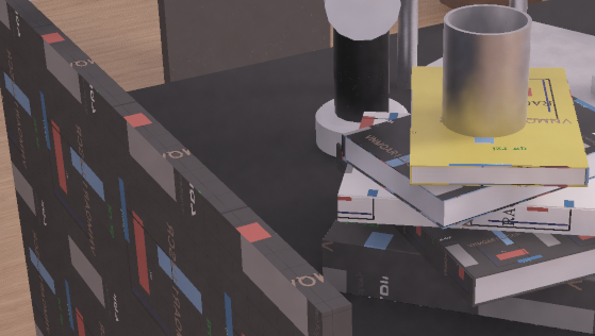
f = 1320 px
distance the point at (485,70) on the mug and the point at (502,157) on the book About 2.6 inches apart.
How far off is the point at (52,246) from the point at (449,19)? About 21 inches apart.
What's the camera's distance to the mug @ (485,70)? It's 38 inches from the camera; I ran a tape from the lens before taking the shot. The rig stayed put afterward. It's 38 inches away.
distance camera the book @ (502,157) The camera is 37.7 inches from the book @ (502,157).
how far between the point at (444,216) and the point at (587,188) Straight line: 5 inches.
